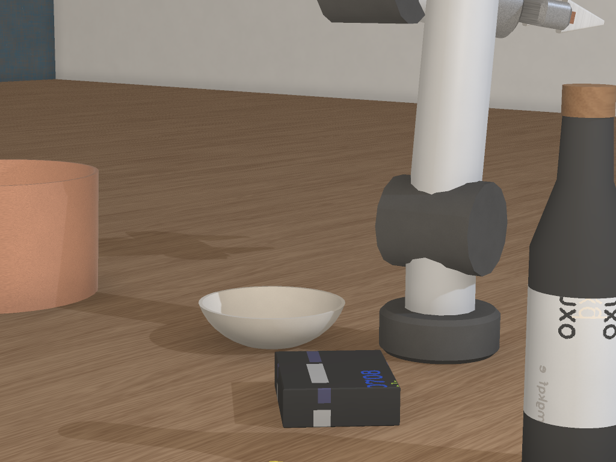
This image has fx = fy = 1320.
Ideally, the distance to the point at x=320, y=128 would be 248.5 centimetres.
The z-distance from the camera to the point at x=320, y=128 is 287.9 centimetres.
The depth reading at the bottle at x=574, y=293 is 73.1 centimetres.
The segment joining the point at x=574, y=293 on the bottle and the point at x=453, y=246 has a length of 27.5 centimetres.
